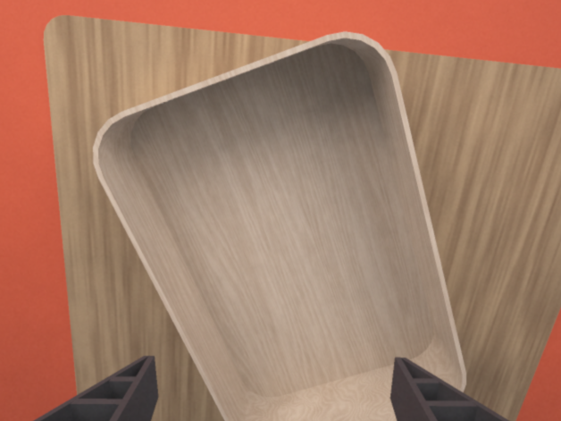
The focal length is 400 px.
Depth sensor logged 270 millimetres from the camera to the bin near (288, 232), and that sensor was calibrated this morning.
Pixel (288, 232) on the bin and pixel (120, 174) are 112 millimetres apart.
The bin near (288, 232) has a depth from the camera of 270 millimetres.
